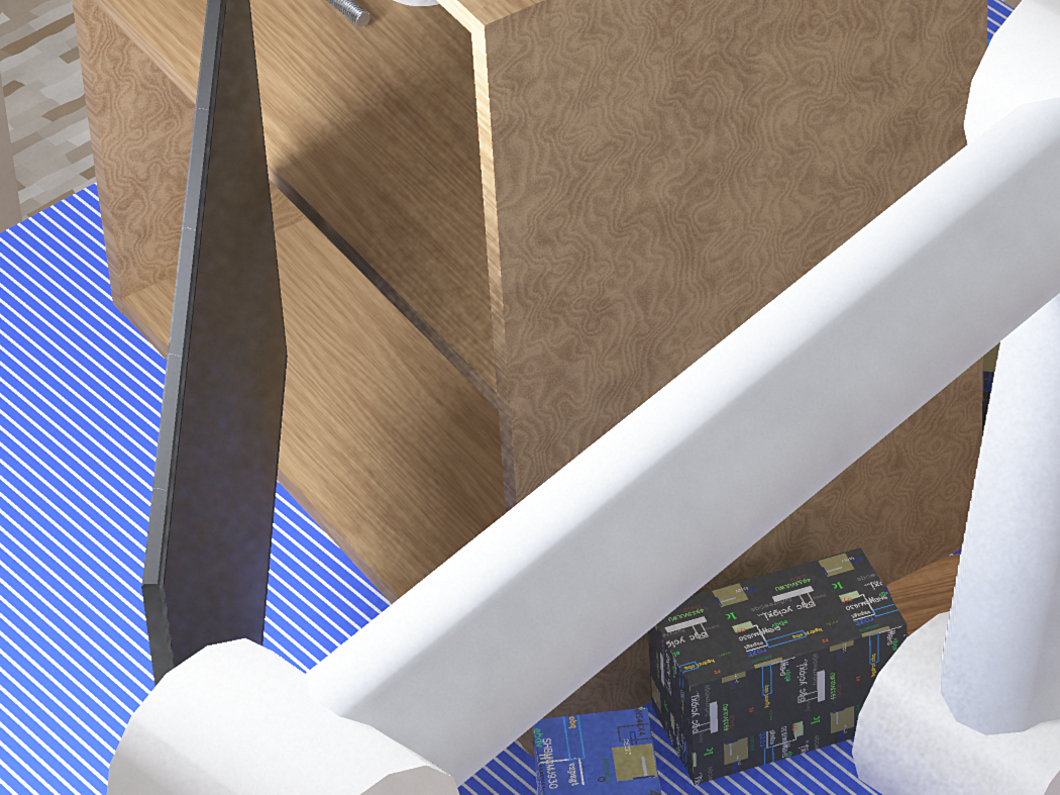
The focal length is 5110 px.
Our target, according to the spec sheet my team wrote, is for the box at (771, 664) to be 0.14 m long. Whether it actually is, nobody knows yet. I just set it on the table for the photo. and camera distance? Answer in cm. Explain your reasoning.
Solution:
Physical size ~ 15.0 cm
Edge pixels: (652, 702), (906, 627)
Apparent size = sqrt((906 - 652)**2 + (702 - 627)**2) = 265 px
Distance from the camera = focal length * physical size / apparent size = 5110 * 15.0 / 265 = 289.2 cm
